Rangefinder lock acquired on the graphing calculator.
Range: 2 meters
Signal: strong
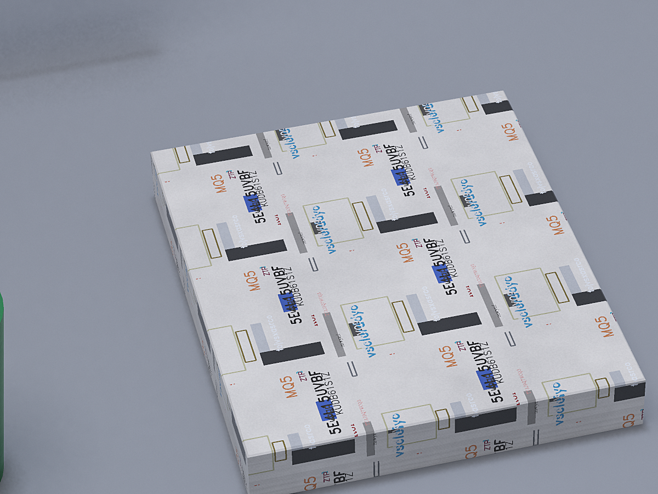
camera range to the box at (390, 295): 1.3 meters.
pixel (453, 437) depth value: 1.2 meters.
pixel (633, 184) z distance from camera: 1.4 meters.
